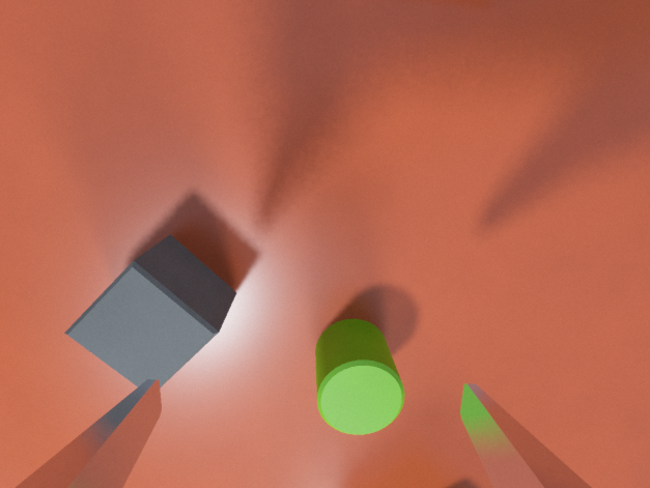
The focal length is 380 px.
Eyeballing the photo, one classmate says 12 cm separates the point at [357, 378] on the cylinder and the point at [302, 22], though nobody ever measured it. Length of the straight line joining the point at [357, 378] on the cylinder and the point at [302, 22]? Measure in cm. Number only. 12.2
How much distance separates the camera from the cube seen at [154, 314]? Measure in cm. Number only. 11.6
